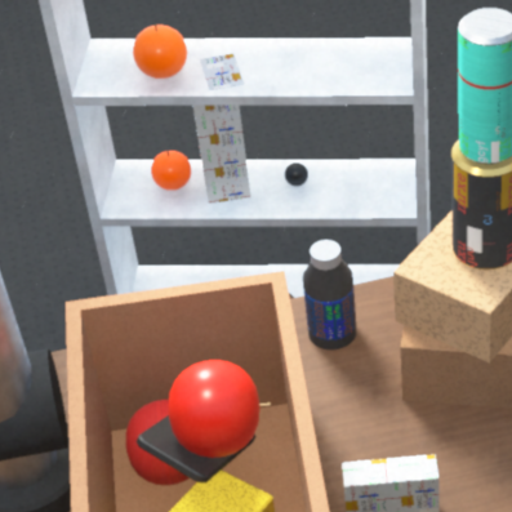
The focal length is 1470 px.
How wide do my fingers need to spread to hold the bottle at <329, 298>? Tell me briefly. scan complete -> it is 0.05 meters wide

0.05 meters, as you mentioned.

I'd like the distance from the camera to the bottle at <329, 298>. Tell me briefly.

Depth: 1.49 meters.

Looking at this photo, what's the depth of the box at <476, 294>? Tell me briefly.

It's 1.39 meters away.

